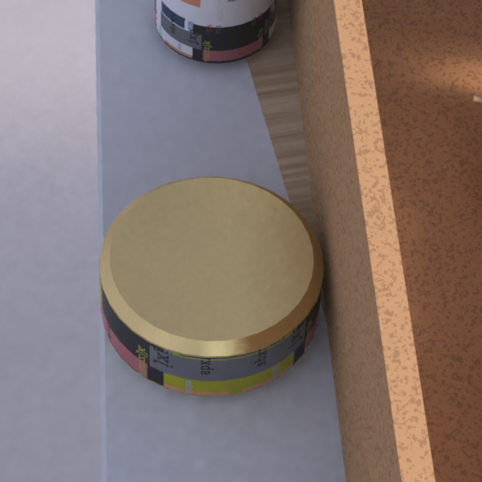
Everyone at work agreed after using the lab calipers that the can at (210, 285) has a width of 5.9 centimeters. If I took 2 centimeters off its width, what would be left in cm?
3.9 centimeters.
